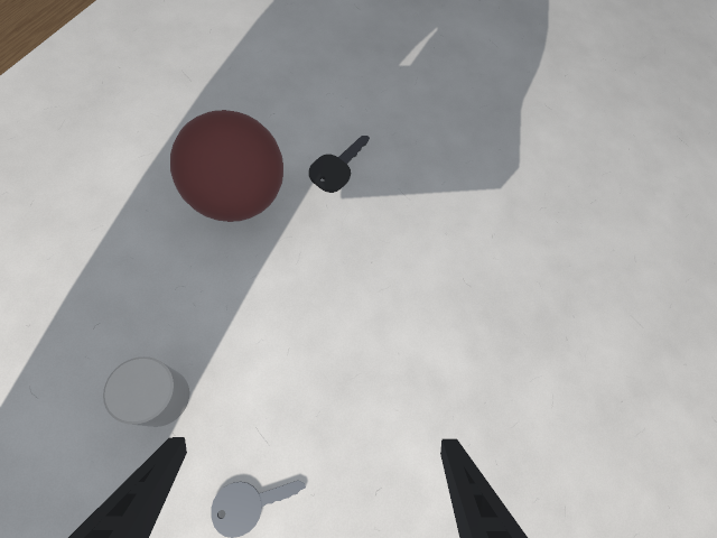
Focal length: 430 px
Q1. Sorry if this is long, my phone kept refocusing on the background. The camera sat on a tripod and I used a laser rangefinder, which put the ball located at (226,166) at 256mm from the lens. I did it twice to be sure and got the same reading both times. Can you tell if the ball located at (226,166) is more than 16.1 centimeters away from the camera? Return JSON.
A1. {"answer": true}

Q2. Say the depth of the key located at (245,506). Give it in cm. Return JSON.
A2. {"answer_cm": 24.8}

